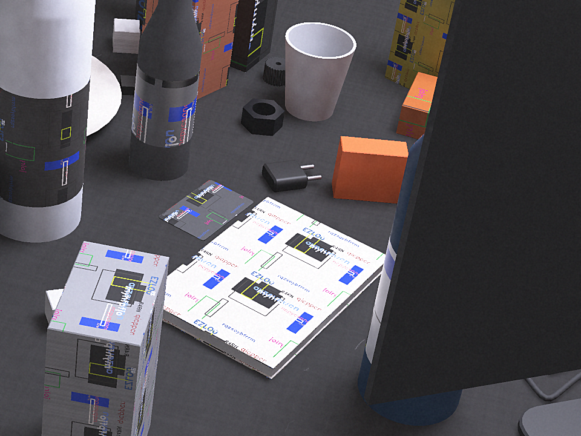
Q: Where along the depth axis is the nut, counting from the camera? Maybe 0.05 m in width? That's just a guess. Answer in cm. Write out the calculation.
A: Actual size ≈ 4.4 cm
Edge pixels: (242, 115), (283, 119)
Apparent size = √((283 − 242)² + (119 − 115)²) = 41 px
Focal length ≈ 1460 px
Distance from the camera = focal length × actual size ÷ apparent size = 1460 × 4.4 ÷ 41 = 156.7 cm
